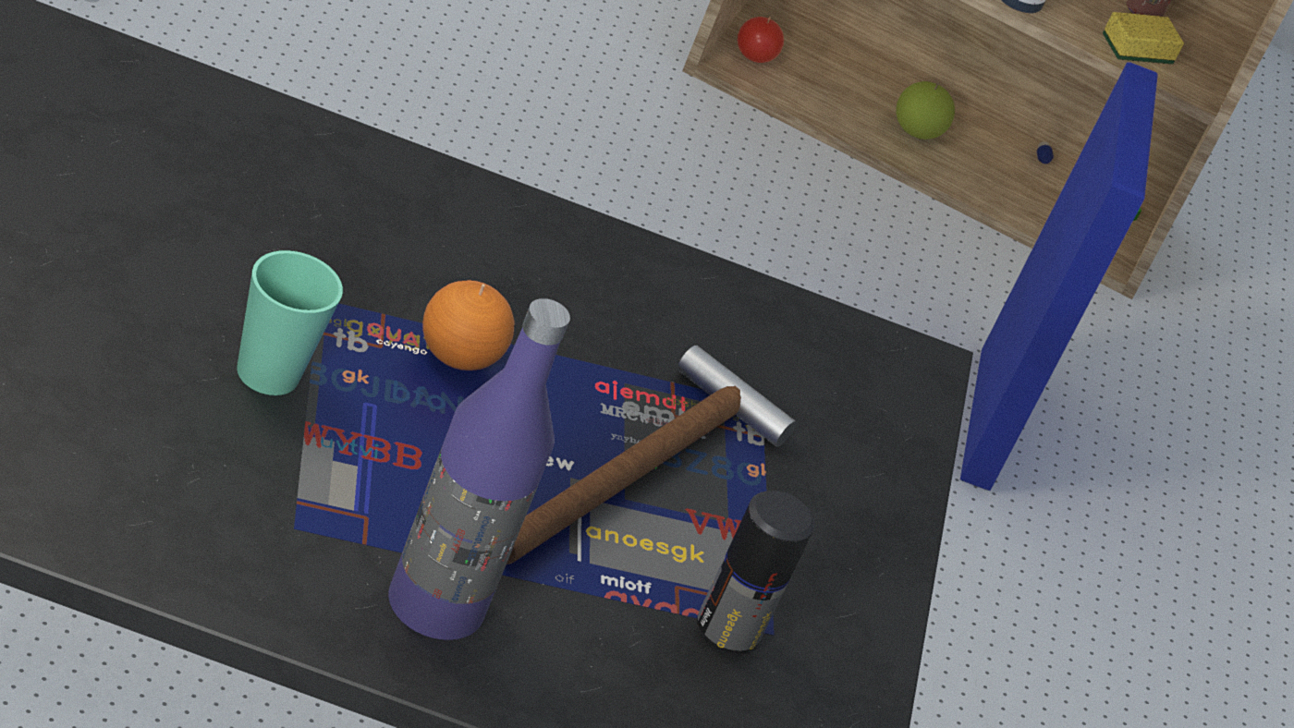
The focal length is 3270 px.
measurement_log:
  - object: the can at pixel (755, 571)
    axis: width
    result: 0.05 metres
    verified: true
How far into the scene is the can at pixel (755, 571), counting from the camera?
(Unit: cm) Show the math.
Physical size = 5.0 cm (as stated)
Edges: (724, 556), (786, 586)
Size in pixels = √((786 − 724)² + (586 − 556)²) = 69 px
Distance = focal length × physical size / size in pixels = 3270 × 5.0 / 69 = 237.0 cm
